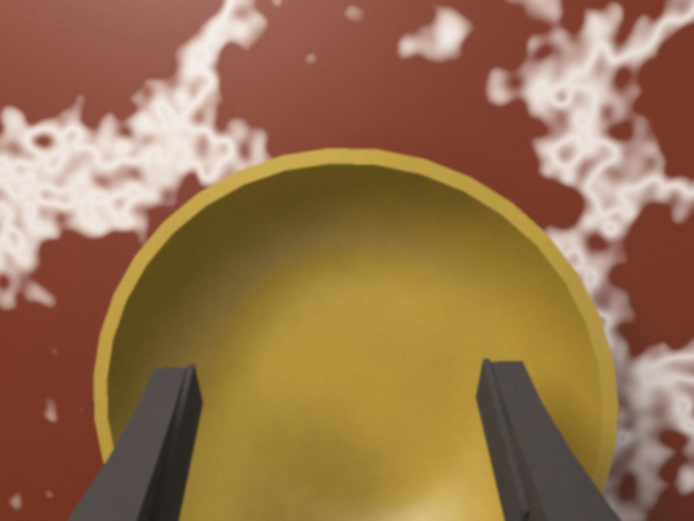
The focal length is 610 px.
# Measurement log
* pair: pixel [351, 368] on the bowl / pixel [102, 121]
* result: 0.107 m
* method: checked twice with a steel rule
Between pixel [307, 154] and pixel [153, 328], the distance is 0.067 m.
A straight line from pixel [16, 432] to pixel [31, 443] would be 0.006 m long.
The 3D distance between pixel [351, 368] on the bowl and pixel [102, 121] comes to 0.107 m.
